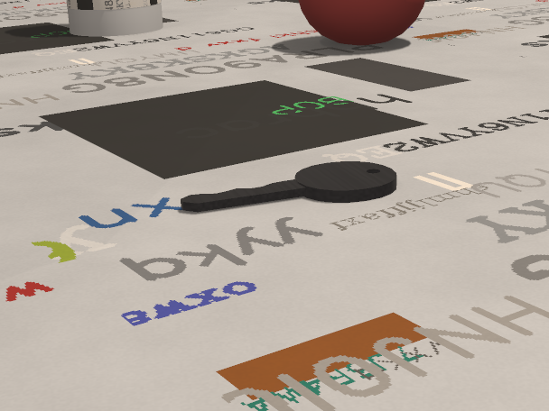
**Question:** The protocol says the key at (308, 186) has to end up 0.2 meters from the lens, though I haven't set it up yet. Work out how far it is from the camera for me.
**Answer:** The camera is 0.258 meters from the key at (308, 186).

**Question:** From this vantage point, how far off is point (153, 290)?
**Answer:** 0.204 meters or so.

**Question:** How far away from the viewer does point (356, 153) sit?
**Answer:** I'd estimate 0.299 meters.

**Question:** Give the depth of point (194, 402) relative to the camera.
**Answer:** That's 0.16 meters.

